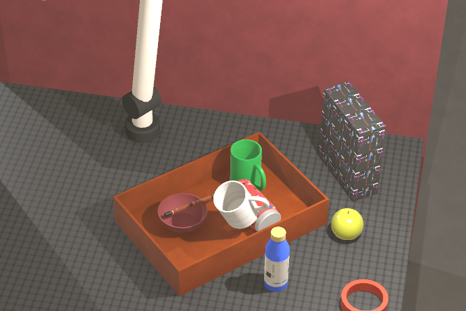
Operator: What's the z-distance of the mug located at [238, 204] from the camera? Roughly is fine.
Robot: 2.9 m
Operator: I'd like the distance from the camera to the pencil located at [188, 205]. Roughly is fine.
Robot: 2.9 m
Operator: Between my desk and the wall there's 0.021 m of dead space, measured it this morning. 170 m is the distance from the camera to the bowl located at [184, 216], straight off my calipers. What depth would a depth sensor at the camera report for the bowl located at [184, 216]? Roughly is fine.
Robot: I think there's been a mix-up: it looks like 3 m, not 170 m.
